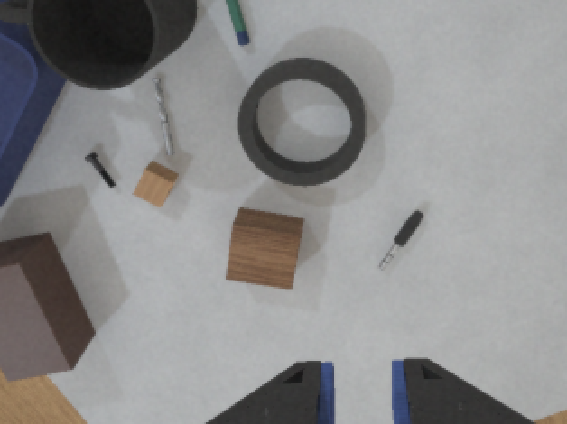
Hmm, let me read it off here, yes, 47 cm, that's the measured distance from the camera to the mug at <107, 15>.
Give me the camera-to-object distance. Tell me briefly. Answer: It's 47 cm away.
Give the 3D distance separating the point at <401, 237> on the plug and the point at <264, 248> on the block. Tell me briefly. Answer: It comes to 11 cm.
